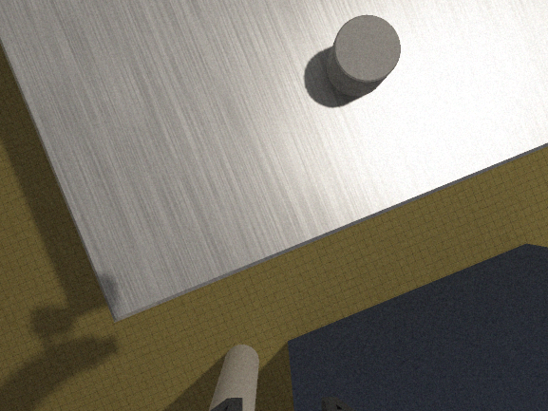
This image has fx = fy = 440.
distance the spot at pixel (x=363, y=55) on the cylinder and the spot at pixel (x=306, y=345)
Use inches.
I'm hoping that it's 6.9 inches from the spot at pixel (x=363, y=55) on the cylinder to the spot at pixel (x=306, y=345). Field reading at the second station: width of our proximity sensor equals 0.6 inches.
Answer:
37.8 inches.
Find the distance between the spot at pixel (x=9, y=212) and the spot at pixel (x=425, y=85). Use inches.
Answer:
47.5 inches.
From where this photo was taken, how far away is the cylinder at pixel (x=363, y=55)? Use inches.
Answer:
7.4 inches.
